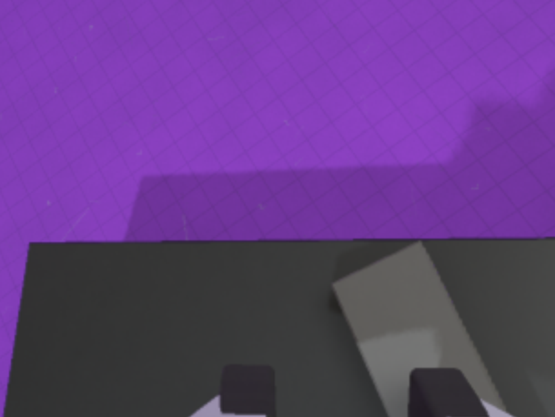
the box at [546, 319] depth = 16.3 centimetres.
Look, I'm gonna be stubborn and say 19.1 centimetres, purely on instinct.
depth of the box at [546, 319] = 16.3 centimetres.
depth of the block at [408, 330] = 15.9 centimetres.
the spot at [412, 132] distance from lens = 23.6 centimetres.
